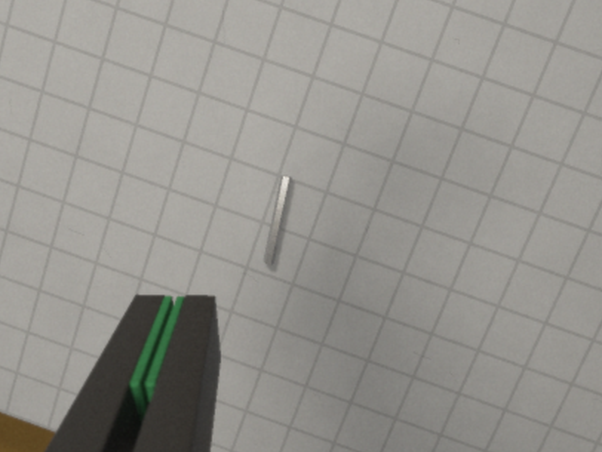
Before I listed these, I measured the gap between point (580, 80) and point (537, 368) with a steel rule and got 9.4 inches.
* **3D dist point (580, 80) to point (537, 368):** 9.4 inches
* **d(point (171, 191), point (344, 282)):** 6.6 inches
